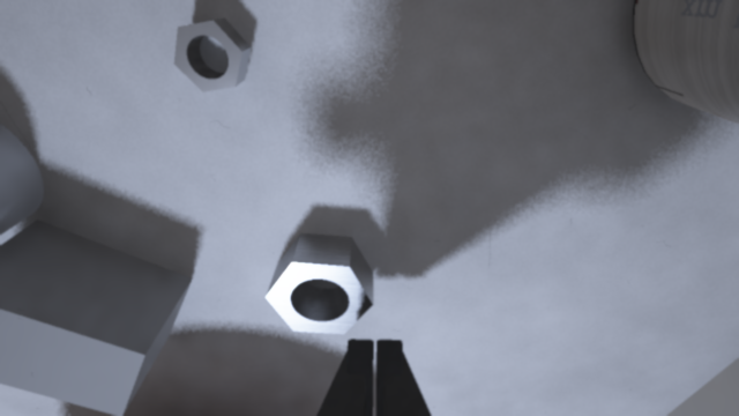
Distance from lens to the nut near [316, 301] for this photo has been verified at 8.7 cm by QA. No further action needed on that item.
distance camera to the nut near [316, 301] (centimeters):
8.7
